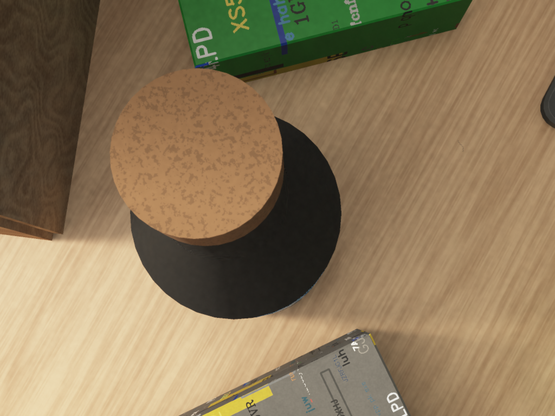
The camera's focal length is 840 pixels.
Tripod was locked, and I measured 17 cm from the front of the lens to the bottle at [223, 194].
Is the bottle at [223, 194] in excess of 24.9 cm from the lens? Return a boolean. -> false
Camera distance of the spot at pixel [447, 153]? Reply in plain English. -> That's 44.5 cm.
